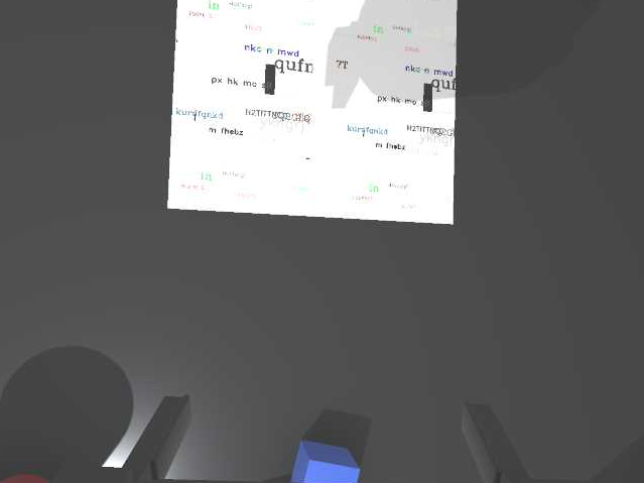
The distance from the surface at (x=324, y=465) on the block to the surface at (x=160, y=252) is 17.5 centimetres.
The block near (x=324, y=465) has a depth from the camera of 28.3 centimetres.
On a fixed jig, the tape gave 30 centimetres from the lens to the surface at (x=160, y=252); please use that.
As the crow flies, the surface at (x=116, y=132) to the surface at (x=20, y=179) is 6.5 centimetres.
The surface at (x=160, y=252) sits 30 centimetres from the camera.
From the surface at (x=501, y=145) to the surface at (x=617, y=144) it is 10.8 centimetres.
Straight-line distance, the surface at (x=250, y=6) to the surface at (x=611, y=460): 44.6 centimetres.
